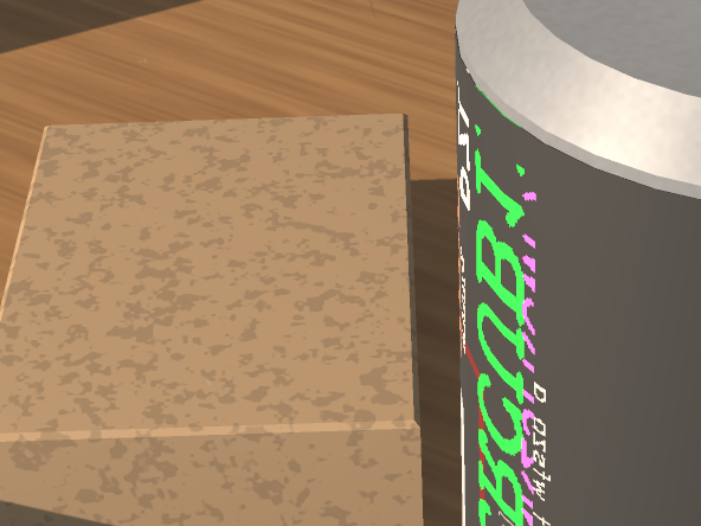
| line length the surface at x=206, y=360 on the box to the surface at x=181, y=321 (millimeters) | 11 |
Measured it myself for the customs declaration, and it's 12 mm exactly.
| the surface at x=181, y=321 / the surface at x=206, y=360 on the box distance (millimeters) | 12 |
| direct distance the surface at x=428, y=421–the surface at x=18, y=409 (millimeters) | 80 |
